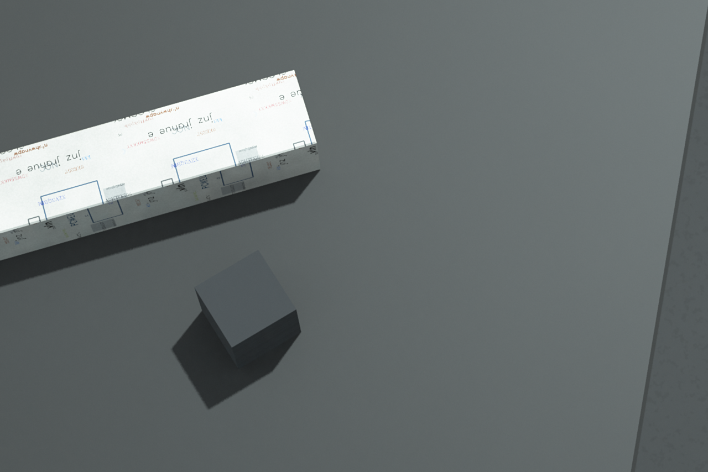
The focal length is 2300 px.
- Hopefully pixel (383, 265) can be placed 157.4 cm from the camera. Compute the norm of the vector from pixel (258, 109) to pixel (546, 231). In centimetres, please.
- 15.8 cm
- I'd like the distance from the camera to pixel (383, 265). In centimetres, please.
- 116.4 cm
